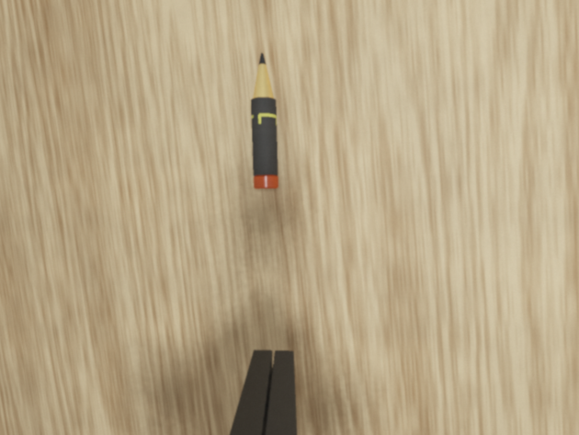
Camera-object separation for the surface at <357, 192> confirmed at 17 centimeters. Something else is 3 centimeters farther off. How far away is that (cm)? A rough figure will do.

20 centimeters

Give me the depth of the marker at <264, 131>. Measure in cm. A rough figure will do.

16 centimeters

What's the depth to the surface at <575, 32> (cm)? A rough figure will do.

14 centimeters

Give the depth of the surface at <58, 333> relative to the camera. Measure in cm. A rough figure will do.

23 centimeters

